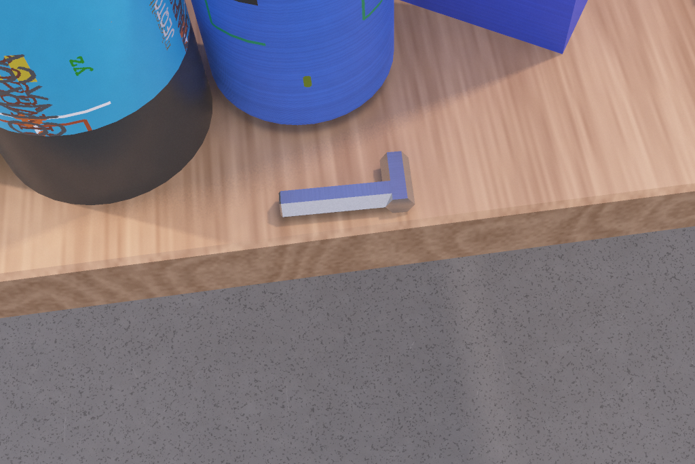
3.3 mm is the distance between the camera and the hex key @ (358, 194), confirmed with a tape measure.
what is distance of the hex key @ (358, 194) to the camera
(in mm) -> I think there's been a mix-up: it looks like 289 mm, not 3.3 mm.
